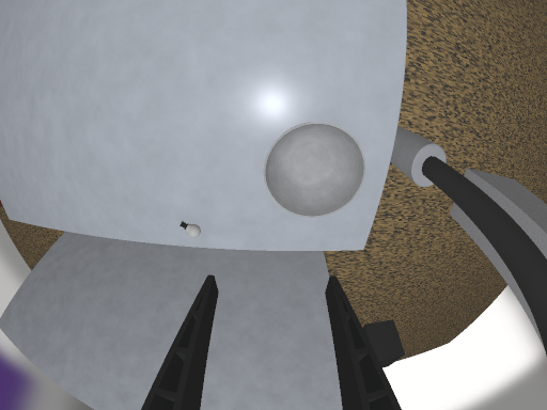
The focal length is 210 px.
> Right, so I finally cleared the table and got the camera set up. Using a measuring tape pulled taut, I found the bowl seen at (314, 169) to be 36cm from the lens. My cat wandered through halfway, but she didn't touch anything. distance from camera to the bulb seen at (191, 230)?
40.7cm.
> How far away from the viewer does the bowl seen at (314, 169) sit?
36cm.
